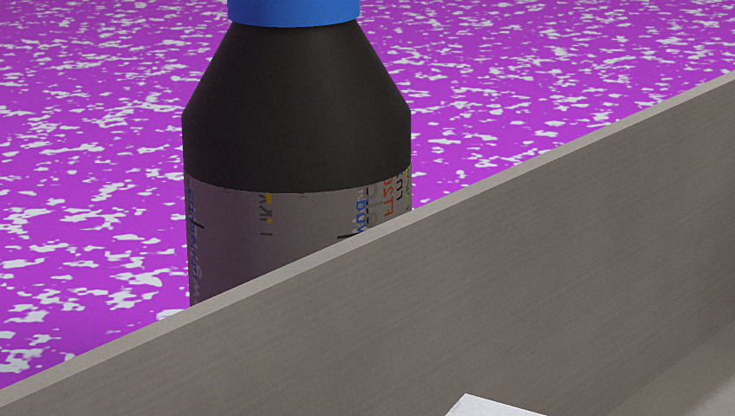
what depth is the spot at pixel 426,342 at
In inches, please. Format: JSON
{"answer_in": 12.1}

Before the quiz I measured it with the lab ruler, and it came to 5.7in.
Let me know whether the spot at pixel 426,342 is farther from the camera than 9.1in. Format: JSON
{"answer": false}

